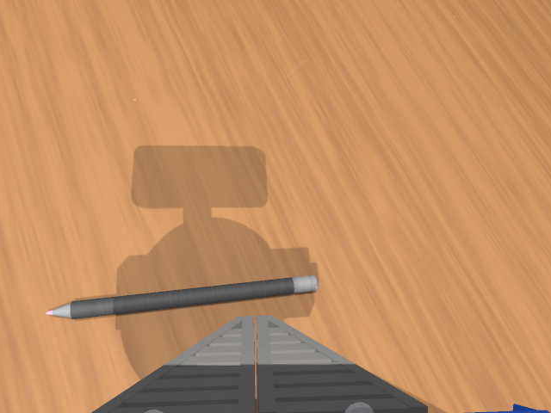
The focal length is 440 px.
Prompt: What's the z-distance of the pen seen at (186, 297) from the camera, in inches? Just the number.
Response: 8.7

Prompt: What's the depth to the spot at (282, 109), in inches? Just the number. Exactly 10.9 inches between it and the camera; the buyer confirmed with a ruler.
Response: 10.9

